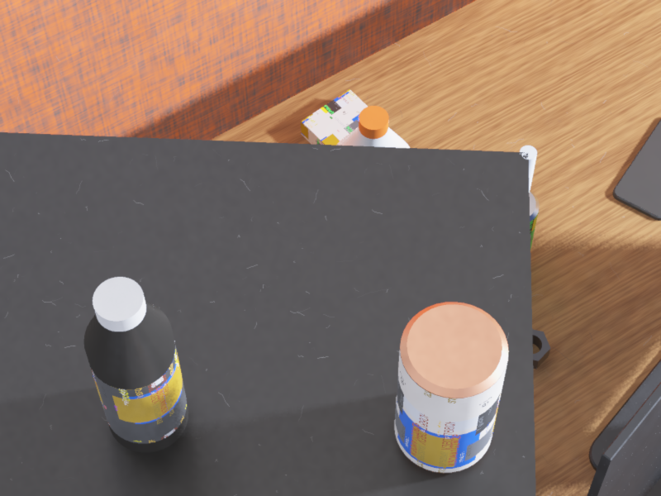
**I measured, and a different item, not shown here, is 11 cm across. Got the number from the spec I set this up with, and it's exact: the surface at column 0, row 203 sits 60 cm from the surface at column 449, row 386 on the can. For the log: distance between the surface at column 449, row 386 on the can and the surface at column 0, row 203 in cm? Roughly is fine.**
60 cm

